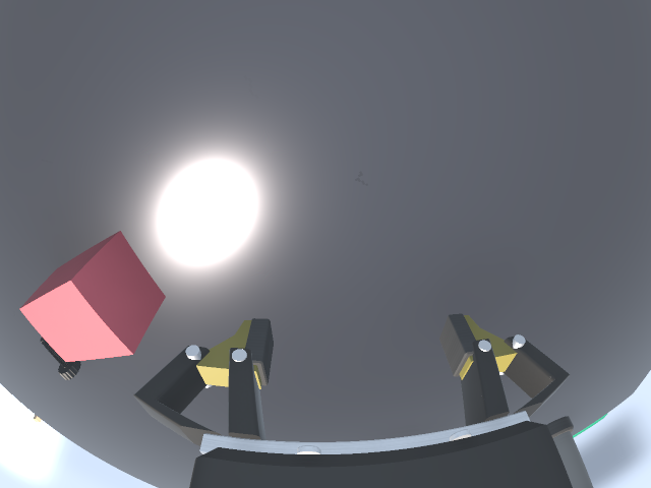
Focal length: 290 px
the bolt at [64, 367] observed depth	12.8 cm.
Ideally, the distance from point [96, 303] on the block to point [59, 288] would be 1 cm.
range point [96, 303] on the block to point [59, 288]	1.5 cm.
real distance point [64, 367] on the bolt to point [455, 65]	26.3 cm.
